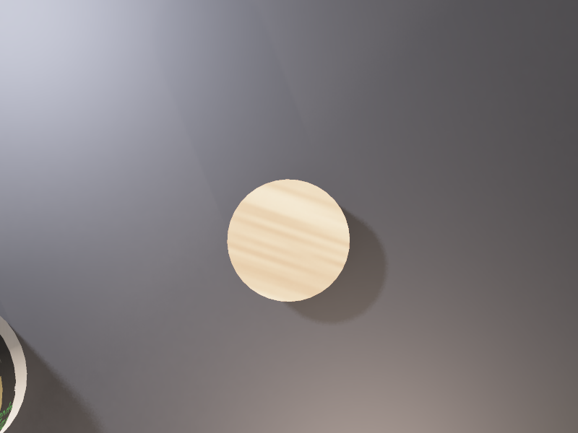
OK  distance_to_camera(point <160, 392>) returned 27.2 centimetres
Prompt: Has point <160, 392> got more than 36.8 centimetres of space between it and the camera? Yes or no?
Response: no

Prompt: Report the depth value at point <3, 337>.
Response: 26.2 centimetres

